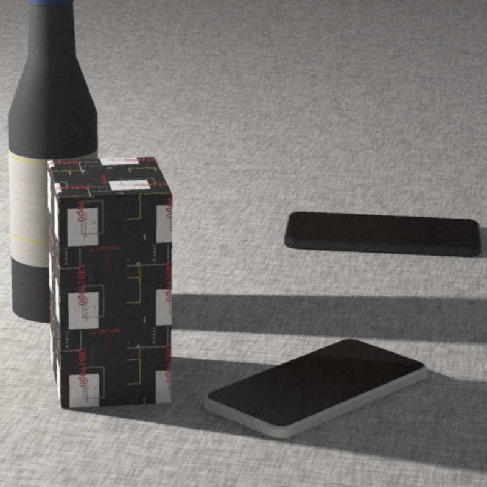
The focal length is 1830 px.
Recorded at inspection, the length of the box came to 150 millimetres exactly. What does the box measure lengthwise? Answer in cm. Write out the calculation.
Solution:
Real span = 15.0 cm (from the question)
There's nothing to calculate: the length is 15.0 cm.
